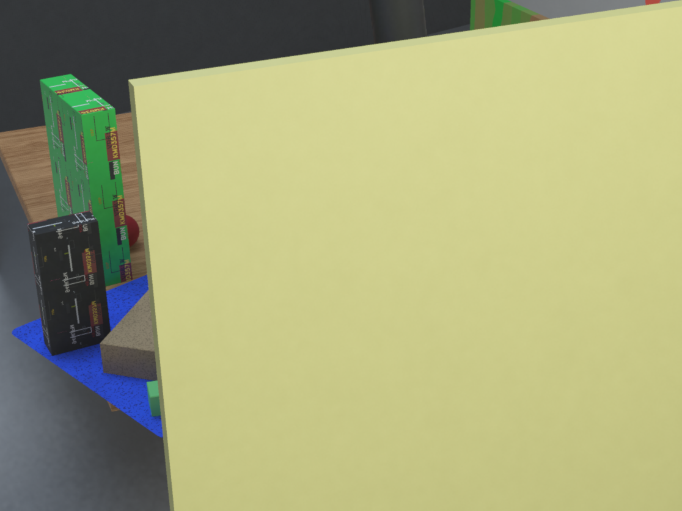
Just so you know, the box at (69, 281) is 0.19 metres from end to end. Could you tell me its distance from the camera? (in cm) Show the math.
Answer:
True span = 19.0 cm, as given
Endpoints: (61, 216), (80, 348)
Span in pixels = sqrt((80 - 61)^2 + (348 - 216)^2) = 133 px
Focal length: about 1190 px
Distance = focal length * true span / span in pixels = 1190 * 19.0 / 133 = 170.0 cm
